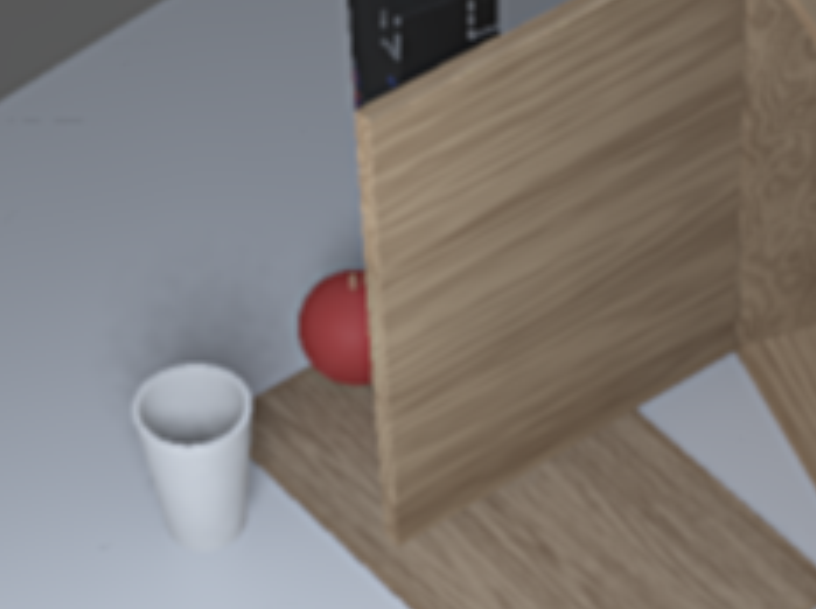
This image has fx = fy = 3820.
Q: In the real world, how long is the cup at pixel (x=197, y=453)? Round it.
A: Along its longest axis, the cup at pixel (x=197, y=453) measures 11 centimetres.
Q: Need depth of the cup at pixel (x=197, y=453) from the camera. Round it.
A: The camera is separated from the cup at pixel (x=197, y=453) by 215 centimetres.
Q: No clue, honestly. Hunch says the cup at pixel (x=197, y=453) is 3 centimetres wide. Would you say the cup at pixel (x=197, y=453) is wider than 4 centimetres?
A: yes
